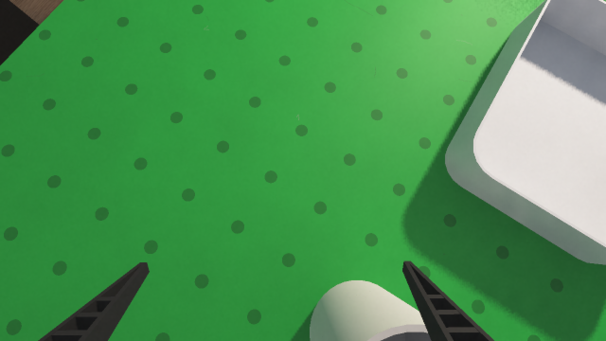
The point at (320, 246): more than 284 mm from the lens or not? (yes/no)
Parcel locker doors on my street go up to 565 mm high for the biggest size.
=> No.
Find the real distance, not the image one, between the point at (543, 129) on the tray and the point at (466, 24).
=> Somewhere around 128 mm.
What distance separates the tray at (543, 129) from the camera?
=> Somewhere near 270 mm.
